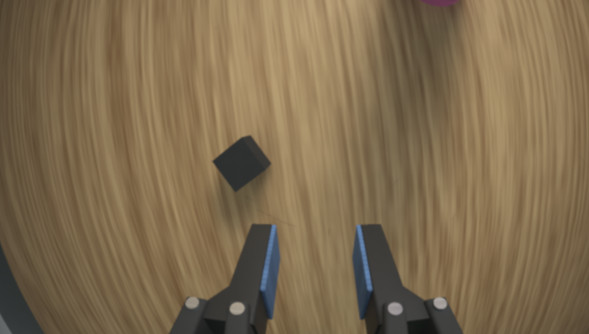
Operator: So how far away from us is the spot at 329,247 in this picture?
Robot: 0.194 meters.
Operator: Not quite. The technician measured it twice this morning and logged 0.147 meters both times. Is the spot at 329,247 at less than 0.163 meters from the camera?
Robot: Yes.
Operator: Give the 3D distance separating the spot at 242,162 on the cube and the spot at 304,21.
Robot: 0.08 meters.
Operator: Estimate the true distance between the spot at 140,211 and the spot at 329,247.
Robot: 0.122 meters.
